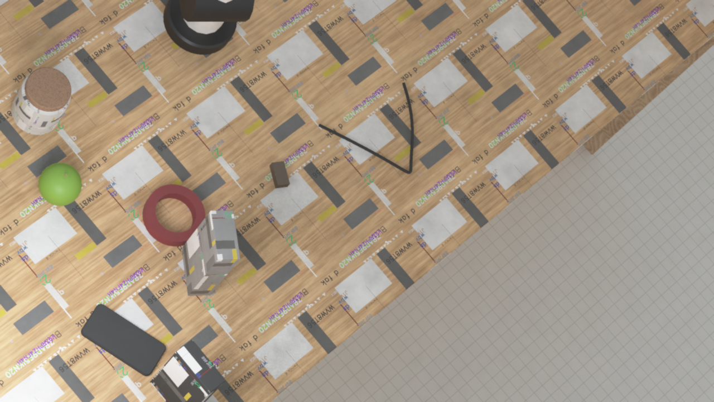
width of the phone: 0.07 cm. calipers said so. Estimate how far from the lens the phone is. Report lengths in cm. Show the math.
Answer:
0.07 cm can't be right, so I'll go by the picture.
Real span ≈ 6.8 cm
Endpoints: (113, 355), (133, 324)
Span in the image = √((133 − 113)² + (355 − 324)²) = 37 px
Focal length ≈ 2290 px
Distance = focal length × real span / span in the image = 2290 × 6.8 / 37 = 420.9 cm
